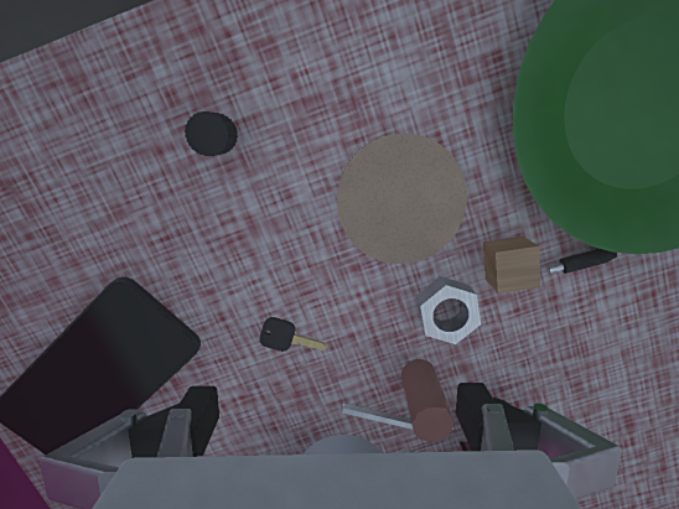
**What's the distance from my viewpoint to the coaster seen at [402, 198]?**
The coaster seen at [402, 198] has a depth from the camera of 30.1 centimeters.

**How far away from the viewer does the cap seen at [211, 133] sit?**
Relative to the camera, the cap seen at [211, 133] sits at a depth of 27.2 centimeters.

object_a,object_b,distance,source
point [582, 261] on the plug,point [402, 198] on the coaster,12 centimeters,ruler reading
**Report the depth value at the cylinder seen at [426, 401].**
The camera sees the cylinder seen at [426, 401] at a depth of 25.8 centimeters.

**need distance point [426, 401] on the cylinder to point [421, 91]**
The vector from point [426, 401] on the cylinder to point [421, 91] has a length of 17.9 centimeters.

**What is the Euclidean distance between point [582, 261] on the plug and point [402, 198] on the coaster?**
The Euclidean distance from point [582, 261] on the plug to point [402, 198] on the coaster measures 12 centimeters.

